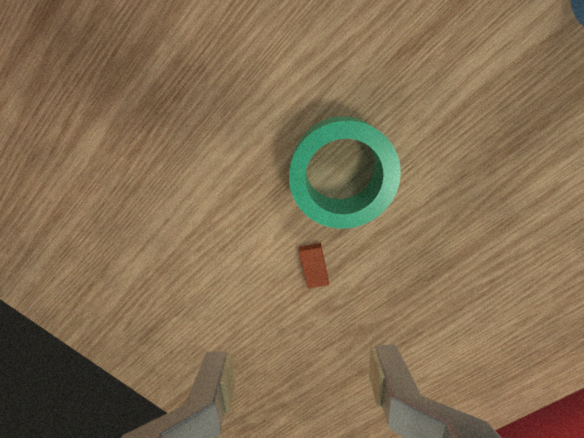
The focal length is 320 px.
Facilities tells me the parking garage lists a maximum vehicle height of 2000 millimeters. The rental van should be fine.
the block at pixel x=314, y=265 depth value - 396 millimeters
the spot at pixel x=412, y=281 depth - 412 millimeters
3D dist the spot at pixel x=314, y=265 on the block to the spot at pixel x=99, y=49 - 327 millimeters
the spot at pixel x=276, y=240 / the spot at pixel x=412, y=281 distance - 180 millimeters
